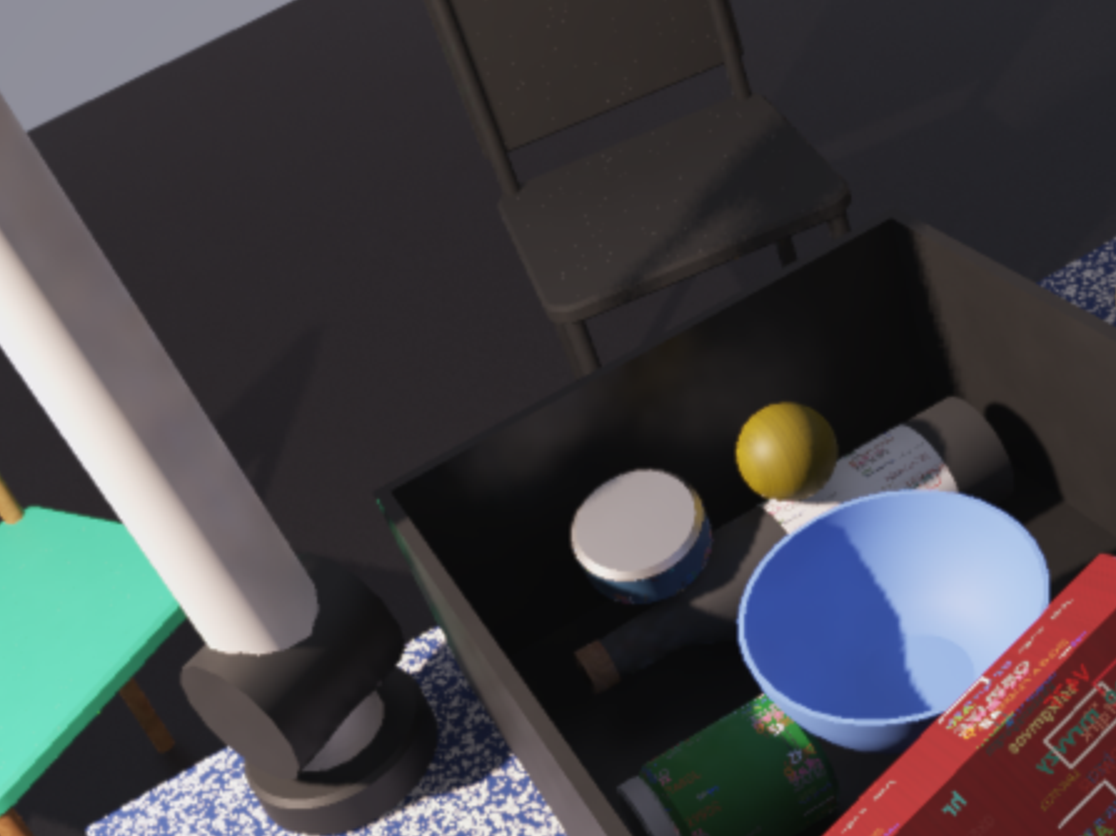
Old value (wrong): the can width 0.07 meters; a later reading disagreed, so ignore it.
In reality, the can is 0.08 meters wide.
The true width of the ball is 0.06 meters.
